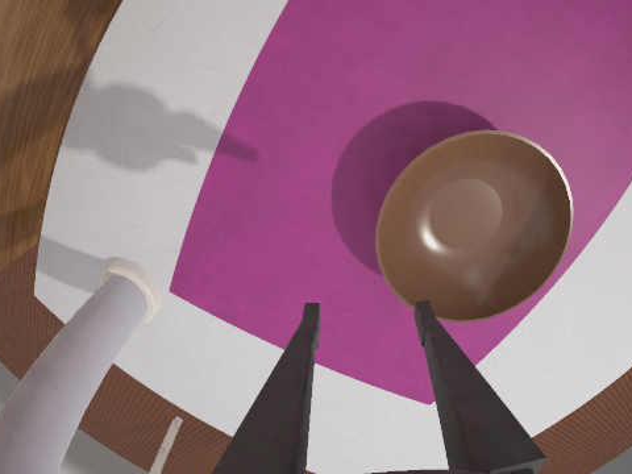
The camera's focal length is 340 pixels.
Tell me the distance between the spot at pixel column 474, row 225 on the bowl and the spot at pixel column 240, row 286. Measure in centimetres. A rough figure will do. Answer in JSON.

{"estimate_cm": 27}

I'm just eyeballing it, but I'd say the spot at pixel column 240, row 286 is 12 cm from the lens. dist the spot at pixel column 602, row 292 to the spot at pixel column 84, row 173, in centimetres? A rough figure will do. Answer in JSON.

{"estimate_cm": 68}

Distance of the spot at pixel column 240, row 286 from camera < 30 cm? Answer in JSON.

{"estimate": false}

